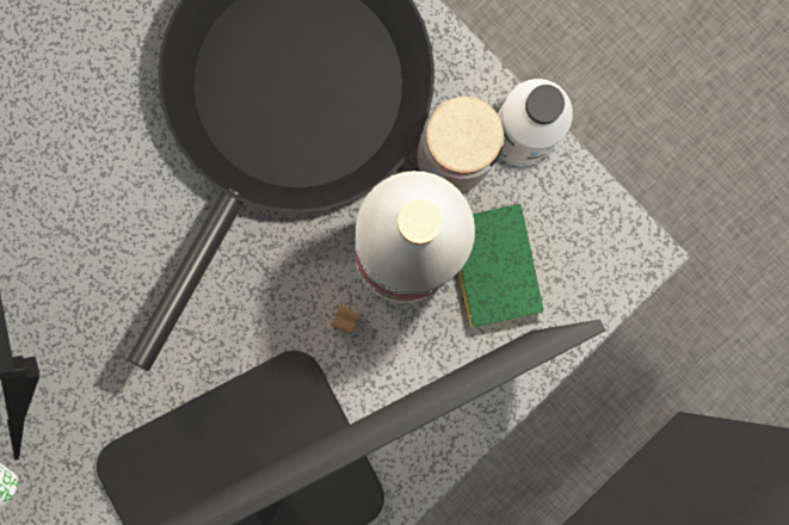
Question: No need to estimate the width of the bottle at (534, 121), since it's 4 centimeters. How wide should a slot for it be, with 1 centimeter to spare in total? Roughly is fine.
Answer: 5 centimeters

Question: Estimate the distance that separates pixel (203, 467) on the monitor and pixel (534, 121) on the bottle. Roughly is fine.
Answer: About 32 centimeters

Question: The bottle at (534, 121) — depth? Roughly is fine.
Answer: About 88 centimeters

